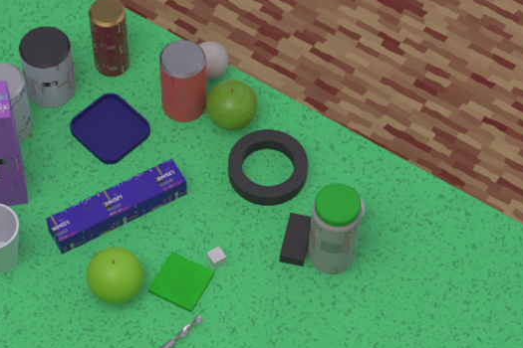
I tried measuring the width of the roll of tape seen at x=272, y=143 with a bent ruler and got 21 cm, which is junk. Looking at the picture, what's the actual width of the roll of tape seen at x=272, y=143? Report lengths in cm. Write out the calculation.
Distance from the camera ≈ 227.7 cm
Edge pixels: (228, 167), (307, 167)
Apparent size = 307 − 228 = 79 px
Focal length ≈ 1600 px
Real size = distance from the camera × apparent size ÷ focal length = 227.7 × 79 ÷ 1600 = 11.2 cm
